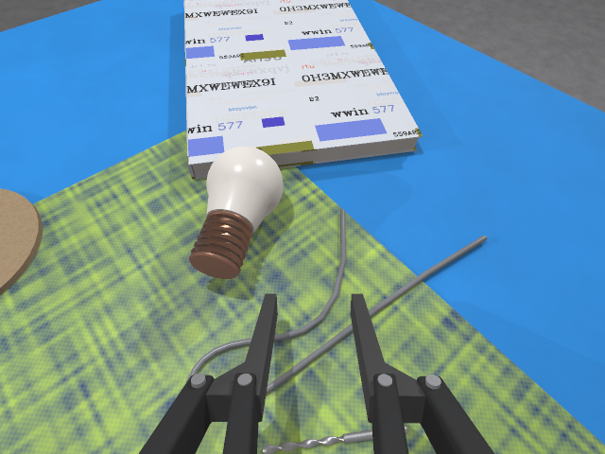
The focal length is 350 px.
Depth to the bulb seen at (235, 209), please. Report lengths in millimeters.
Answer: approximately 172 mm
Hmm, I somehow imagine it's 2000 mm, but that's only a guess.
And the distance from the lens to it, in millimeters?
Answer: approximately 172 mm
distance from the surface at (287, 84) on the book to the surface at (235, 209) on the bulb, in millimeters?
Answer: approximately 135 mm
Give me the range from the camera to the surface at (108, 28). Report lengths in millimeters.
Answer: approximately 326 mm
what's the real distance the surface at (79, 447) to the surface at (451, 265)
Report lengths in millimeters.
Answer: approximately 198 mm
